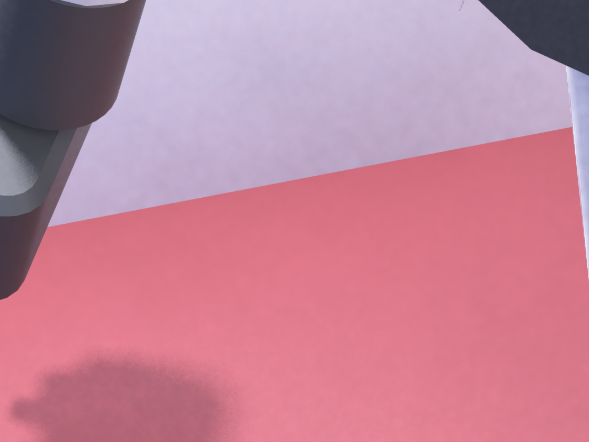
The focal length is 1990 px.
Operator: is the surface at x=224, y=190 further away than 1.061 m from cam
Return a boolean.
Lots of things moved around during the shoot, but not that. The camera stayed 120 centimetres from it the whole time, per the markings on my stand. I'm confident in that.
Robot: True
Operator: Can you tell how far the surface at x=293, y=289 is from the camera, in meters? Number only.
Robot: 1.139
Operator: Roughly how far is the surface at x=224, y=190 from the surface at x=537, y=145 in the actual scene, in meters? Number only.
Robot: 0.195
